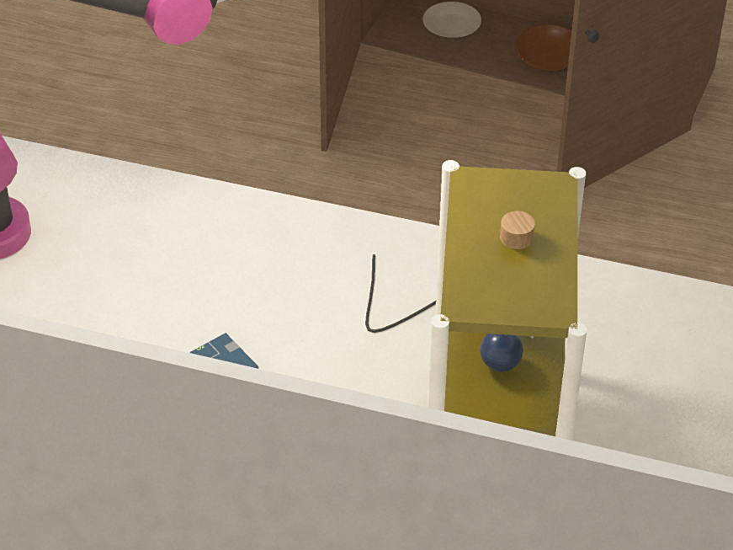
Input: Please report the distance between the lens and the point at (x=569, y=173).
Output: It's roughly 2.42 metres from the lens.
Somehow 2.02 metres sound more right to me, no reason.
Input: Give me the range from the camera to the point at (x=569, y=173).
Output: 2.42 metres, roughly.
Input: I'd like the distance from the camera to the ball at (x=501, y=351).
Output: Looks like 2.39 metres.
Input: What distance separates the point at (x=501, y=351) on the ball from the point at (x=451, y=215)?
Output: The distance is about 0.19 metres.
